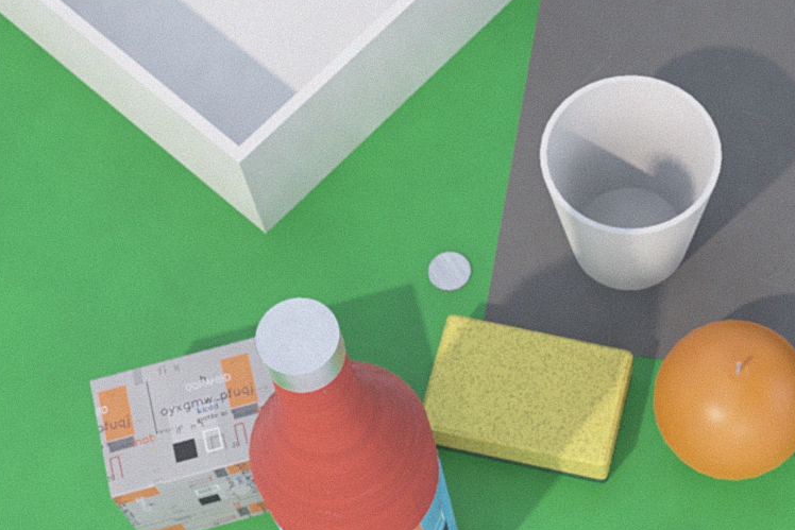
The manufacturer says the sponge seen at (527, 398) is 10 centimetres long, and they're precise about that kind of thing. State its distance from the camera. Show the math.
True span ≈ 10.0 cm (as stated)
Edges: (430, 377), (621, 418)
Span in the image = √((621 − 430)² + (418 − 377)²) = 195 px
Focal length ≈ 1840 px
Distance from the camera = focal length × true span ÷ span in the image = 1840 × 10.0 ÷ 195 = 94.4 cm
